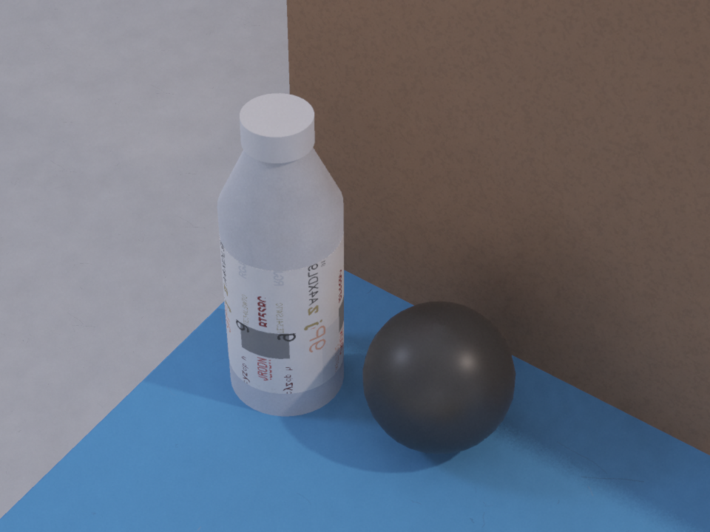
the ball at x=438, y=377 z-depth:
59.6 cm.
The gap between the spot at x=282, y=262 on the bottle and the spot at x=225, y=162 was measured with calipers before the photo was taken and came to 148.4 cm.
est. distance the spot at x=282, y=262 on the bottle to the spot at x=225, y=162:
148.4 cm.
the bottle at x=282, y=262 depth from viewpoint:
59.4 cm.
